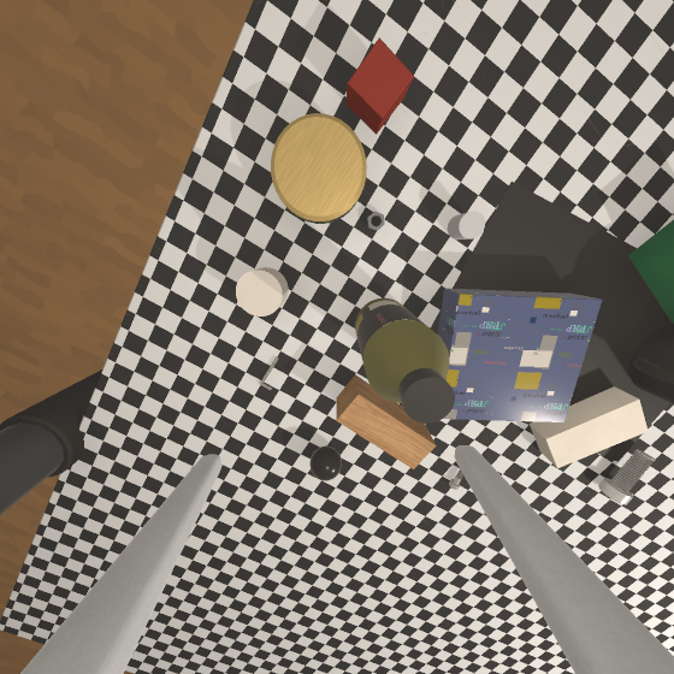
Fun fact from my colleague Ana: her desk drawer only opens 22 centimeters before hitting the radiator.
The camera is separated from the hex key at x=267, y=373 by 34 centimeters.
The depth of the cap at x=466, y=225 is 27 centimeters.
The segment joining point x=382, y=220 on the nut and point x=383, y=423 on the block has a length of 21 centimeters.
